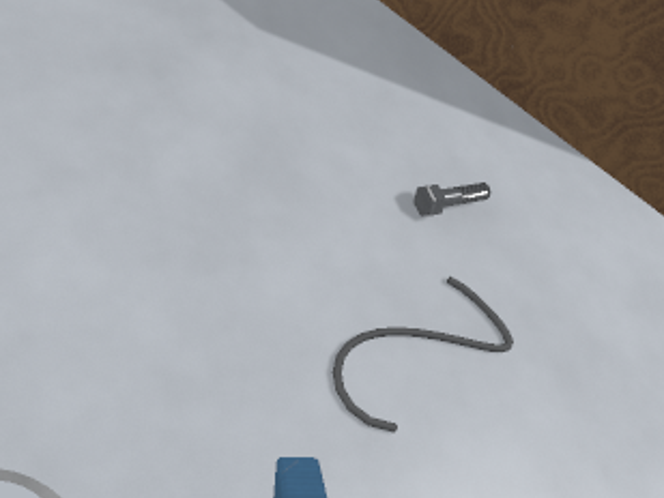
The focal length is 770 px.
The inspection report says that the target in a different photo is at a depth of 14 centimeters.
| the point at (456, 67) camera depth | 51 centimeters |
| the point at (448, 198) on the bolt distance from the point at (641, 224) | 14 centimeters |
